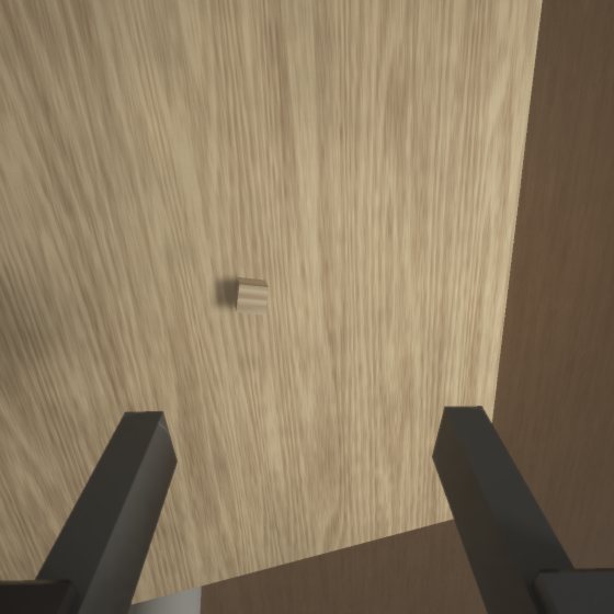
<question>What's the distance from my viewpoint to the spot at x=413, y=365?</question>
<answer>approximately 32.6 centimeters</answer>
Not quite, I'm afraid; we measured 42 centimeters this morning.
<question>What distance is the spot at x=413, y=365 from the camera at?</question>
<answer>42 centimeters</answer>
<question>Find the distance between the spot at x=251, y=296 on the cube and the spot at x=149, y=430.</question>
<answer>approximately 20.7 centimeters</answer>
